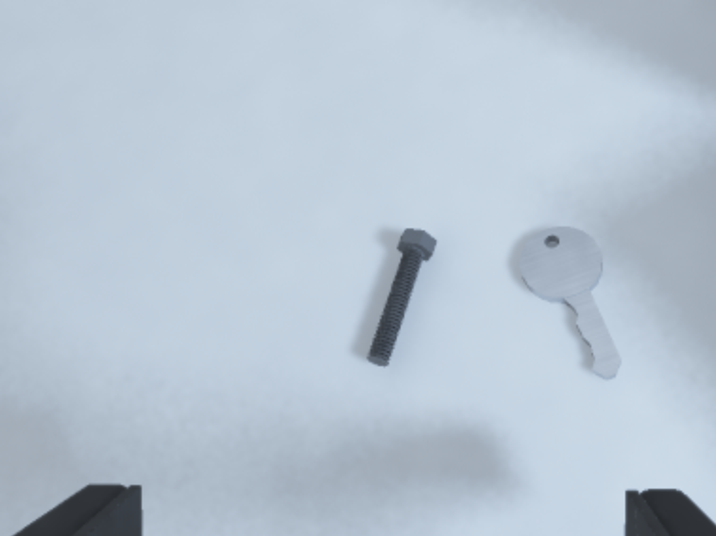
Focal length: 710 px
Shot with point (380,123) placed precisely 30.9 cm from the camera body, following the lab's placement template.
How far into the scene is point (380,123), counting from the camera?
I'll go with the given 30.9 cm.
